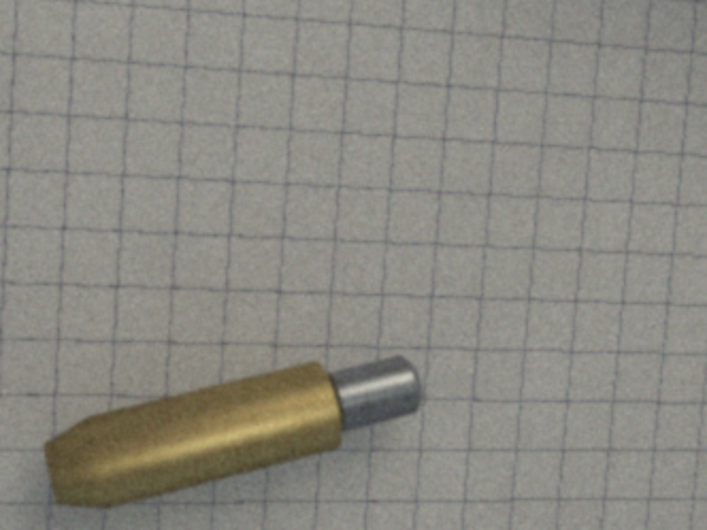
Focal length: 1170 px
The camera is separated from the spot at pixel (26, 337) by 6.5 inches.
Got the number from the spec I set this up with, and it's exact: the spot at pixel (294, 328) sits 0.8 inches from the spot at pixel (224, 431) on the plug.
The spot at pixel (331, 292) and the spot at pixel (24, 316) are 1.7 inches apart.
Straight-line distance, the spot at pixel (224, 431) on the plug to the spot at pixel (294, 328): 0.8 inches.
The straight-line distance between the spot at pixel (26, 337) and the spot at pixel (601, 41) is 3.6 inches.
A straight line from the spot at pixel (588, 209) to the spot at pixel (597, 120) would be 0.5 inches long.
